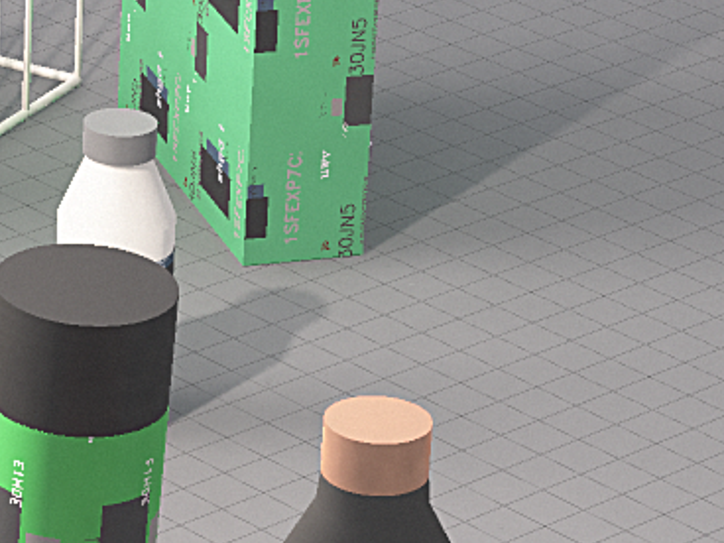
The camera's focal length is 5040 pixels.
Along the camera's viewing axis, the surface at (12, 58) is 2.44 meters out.
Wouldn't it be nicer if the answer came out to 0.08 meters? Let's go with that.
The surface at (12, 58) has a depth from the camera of 2.44 meters.
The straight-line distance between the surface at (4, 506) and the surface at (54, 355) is 0.06 meters.
